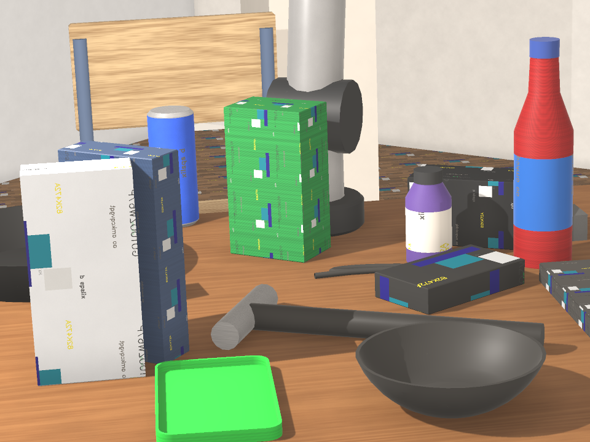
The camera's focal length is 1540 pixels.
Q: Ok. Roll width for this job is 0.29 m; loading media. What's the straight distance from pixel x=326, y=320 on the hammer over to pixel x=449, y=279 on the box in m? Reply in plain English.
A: Around 0.15 m, point to point.
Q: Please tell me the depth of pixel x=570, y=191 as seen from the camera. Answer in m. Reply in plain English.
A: 1.56 m from the camera.
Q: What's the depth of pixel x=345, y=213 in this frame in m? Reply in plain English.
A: That's 1.7 m.
